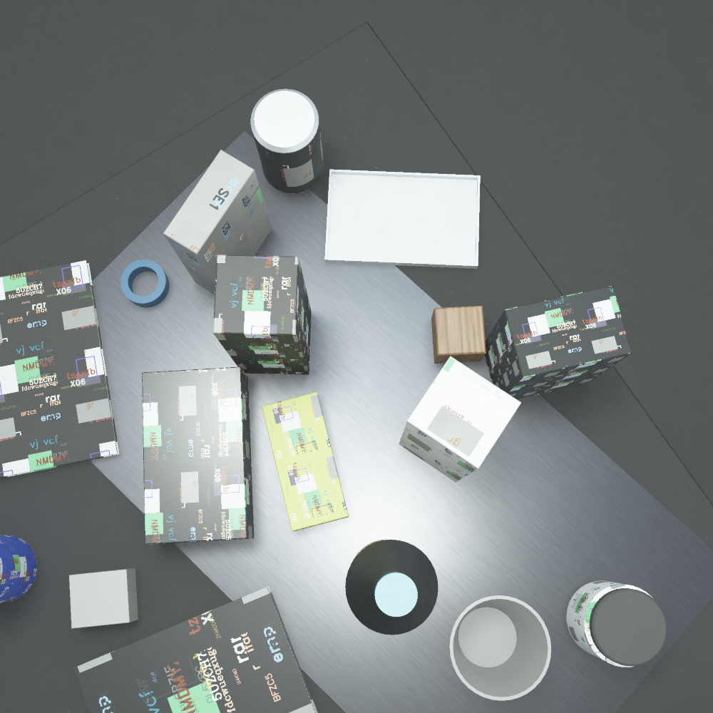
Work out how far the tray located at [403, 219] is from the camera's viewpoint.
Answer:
About 1049mm.
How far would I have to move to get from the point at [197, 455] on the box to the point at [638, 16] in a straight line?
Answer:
About 1269mm.
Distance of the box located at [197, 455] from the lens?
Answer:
About 944mm.
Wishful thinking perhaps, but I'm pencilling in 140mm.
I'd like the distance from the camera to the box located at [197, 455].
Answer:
About 944mm.
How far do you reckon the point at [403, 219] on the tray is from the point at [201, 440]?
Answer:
About 320mm.
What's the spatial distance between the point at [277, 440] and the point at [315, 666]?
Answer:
About 226mm.
